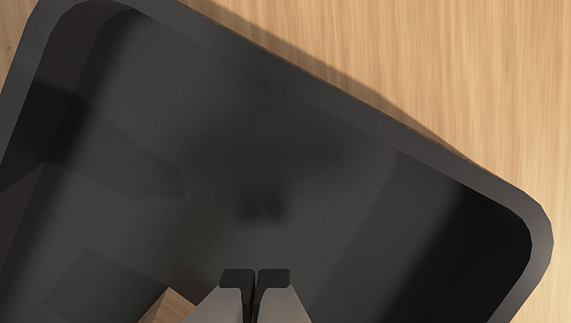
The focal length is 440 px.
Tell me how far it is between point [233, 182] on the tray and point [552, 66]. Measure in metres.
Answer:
~0.11 m
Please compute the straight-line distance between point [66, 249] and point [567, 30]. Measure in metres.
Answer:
~0.17 m
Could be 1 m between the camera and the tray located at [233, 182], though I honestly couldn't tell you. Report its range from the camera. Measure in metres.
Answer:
~0.14 m
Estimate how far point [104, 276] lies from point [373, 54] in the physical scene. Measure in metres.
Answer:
~0.12 m
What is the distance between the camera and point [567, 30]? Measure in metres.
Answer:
~0.13 m
